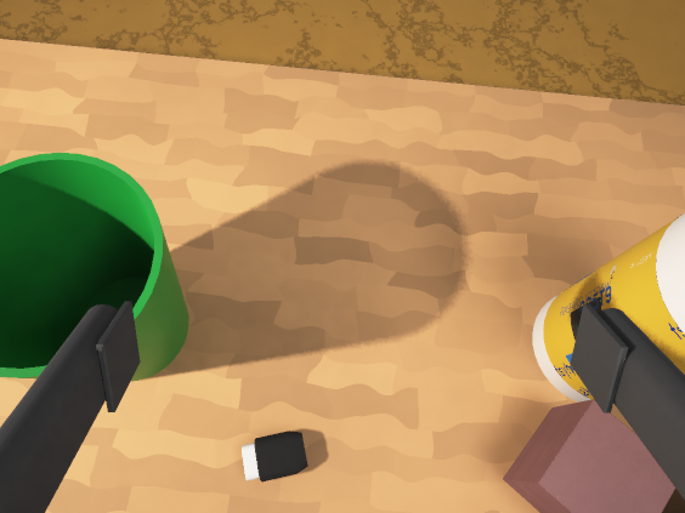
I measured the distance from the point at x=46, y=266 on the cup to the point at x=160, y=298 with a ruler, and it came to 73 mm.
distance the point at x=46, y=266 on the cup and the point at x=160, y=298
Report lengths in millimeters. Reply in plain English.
Measured point to point, the point at x=46, y=266 on the cup and the point at x=160, y=298 are 73 mm apart.

